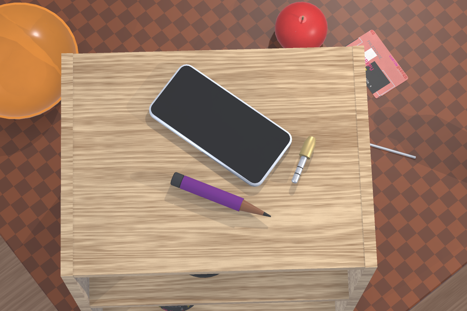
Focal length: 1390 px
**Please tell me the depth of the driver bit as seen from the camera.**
1.85 metres

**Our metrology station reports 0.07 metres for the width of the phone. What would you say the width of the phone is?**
0.07 metres

